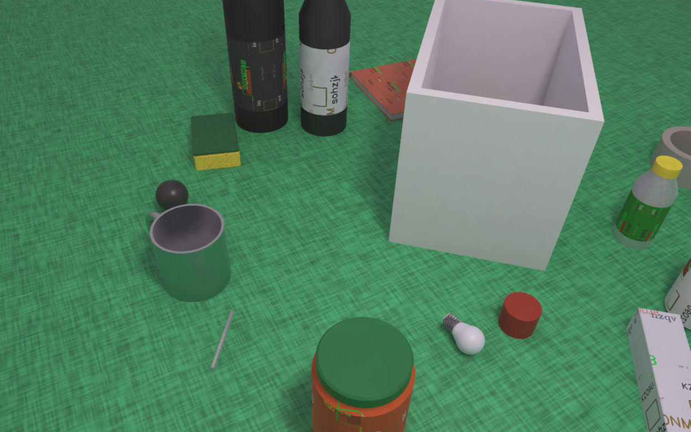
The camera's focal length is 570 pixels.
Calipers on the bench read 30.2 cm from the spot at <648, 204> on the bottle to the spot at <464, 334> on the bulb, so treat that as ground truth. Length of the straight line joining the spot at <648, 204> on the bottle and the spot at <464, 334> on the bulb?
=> 30.2 cm
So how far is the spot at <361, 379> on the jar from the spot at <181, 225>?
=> 33 cm
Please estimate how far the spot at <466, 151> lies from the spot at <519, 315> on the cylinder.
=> 18.9 cm
